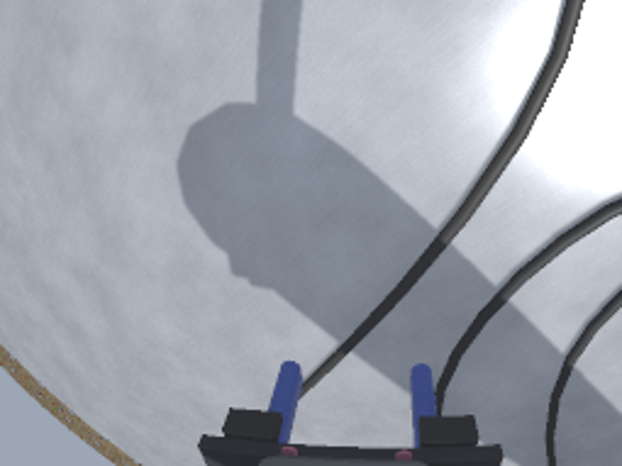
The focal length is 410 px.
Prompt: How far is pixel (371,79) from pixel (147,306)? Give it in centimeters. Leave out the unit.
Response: 19.9

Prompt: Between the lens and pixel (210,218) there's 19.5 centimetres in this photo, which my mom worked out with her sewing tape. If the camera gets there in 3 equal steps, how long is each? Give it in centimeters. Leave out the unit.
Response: 6.5

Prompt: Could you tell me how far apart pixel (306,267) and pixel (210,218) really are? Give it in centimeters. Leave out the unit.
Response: 5.2

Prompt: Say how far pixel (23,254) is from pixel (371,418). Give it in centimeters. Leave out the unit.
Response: 30.1

